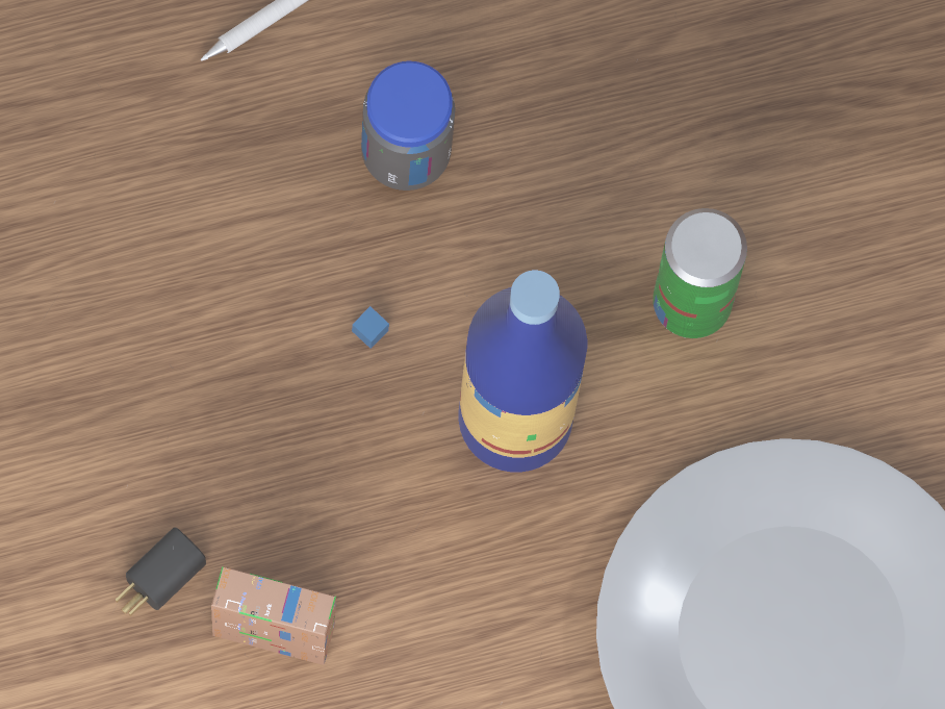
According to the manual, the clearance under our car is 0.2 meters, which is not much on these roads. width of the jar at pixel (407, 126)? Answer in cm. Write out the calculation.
Distance ≈ 385.2 cm
Endpoints: (362, 123), (452, 128)
Size in the image = √((452 − 362)² + (128 − 123)²) = 90 px
Focal length ≈ 5880 px
Physical size = distance × size in the image ÷ focal length = 385.2 × 90 ÷ 5880 = 5.9 cm
